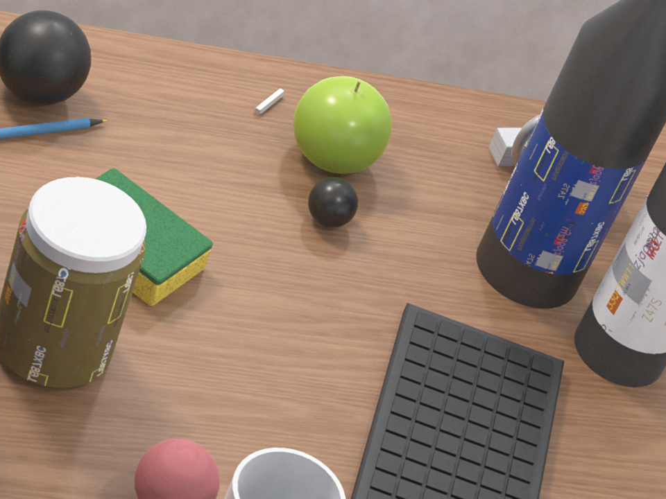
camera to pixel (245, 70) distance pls About 1.75m
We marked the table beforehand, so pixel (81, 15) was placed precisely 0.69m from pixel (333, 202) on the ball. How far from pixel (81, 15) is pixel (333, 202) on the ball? 0.69m
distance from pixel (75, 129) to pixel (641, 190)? About 0.53m
